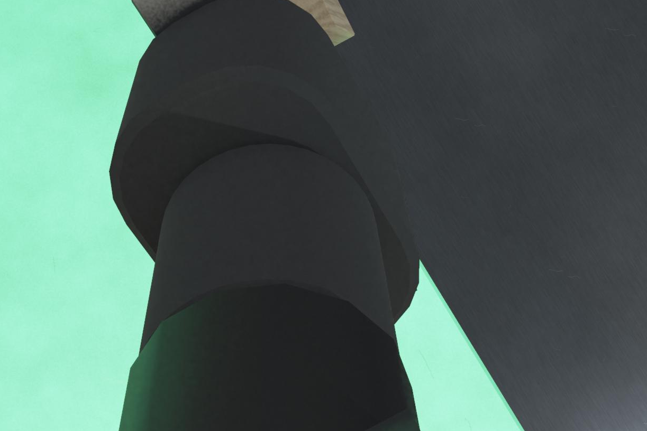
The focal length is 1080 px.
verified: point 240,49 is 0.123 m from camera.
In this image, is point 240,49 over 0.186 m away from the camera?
No
